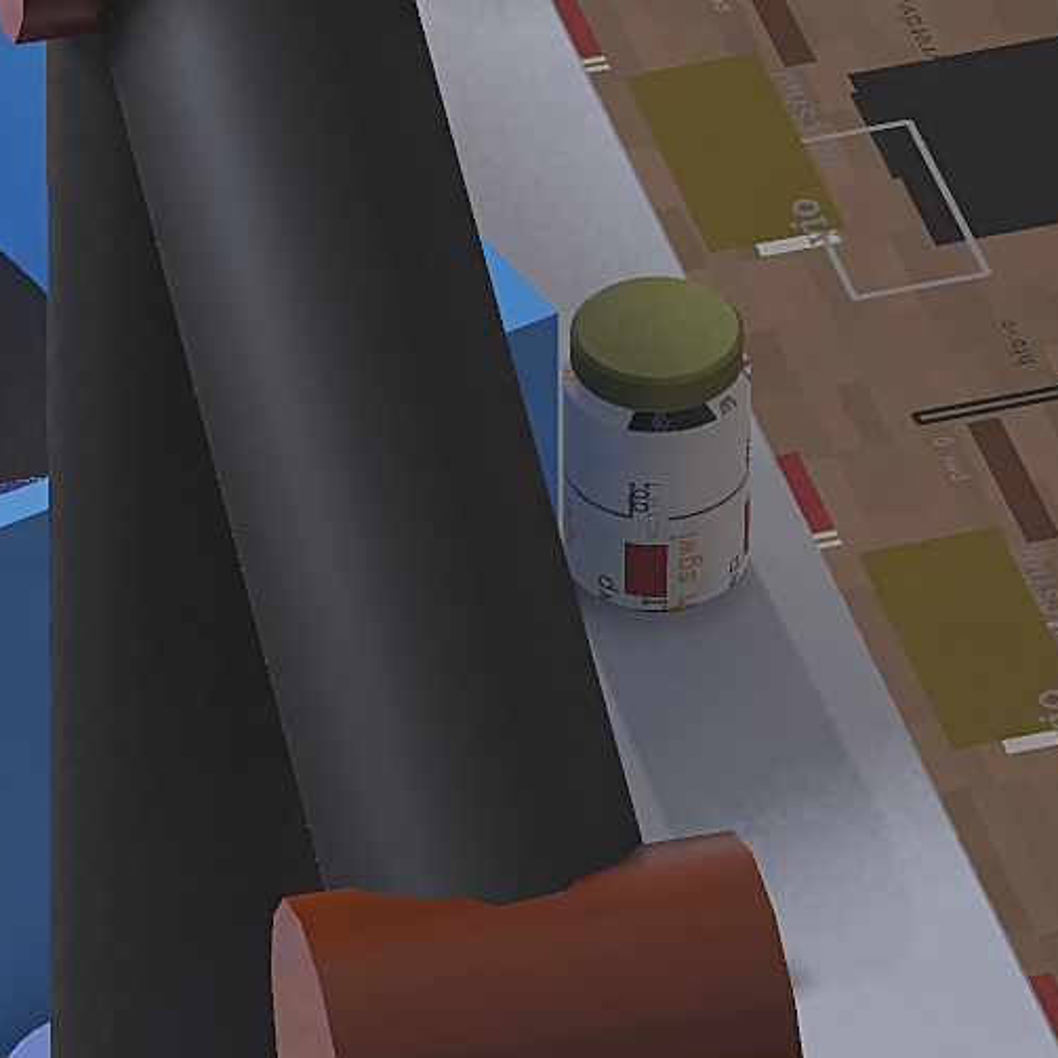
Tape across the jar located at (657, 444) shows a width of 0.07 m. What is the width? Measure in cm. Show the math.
Actual span ≈ 7.0 cm, as given
Answer: 7.0 cm
